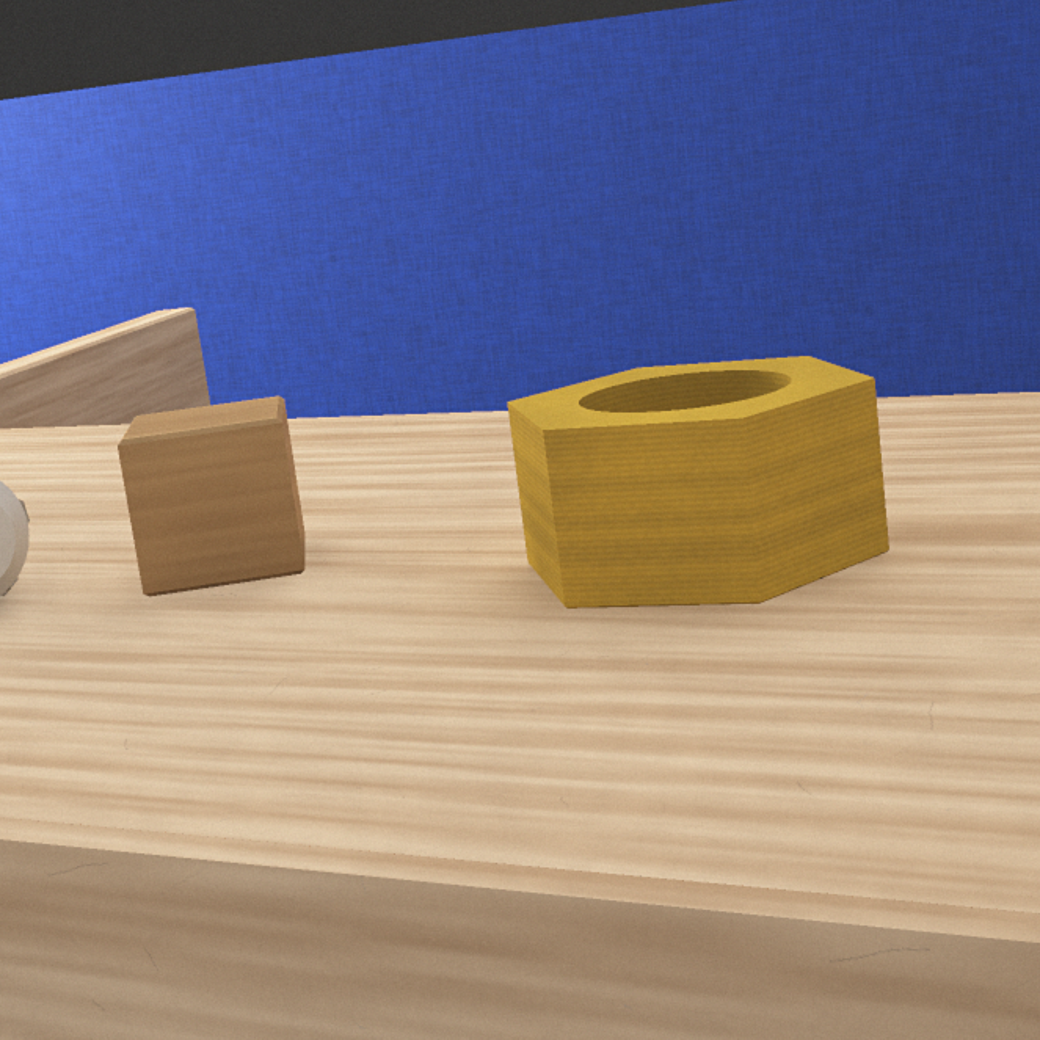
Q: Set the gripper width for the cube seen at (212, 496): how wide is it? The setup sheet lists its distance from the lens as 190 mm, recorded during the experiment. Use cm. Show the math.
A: Depth ≈ 19.0 cm (given)
Endpoints: (130, 508), (295, 483)
Apparent size = sqrt((295 - 130)^2 + (508 - 483)^2) = 167 px
Focal length ≈ 1790 px
Actual size = depth * apparent size / focal length = 19.0 * 167 / 1790 = 1.8 cm
